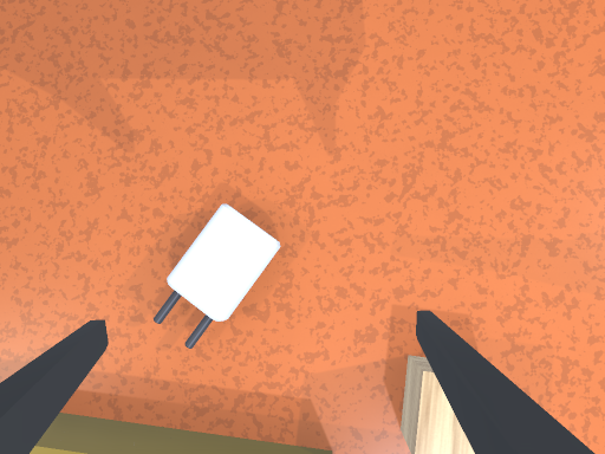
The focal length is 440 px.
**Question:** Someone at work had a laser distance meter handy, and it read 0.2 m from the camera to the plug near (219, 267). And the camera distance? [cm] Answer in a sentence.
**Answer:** It's 20 centimetres away.

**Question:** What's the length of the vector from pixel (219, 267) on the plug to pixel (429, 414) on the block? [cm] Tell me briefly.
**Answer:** 10.8 centimetres

